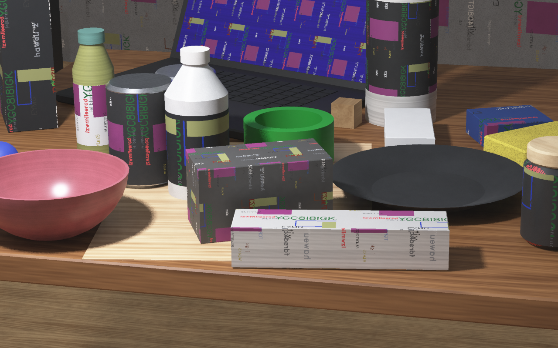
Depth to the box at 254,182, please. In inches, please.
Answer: 49.2 inches
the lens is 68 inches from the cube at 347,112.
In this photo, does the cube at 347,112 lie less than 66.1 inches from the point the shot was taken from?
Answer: no
